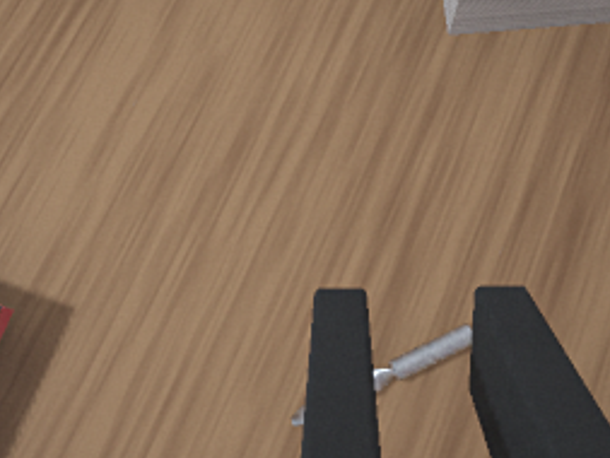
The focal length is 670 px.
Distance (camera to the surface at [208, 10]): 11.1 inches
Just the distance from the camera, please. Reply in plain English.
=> Using the given value, 11.1 inches.
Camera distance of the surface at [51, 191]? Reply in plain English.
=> The depth is 10.4 inches.
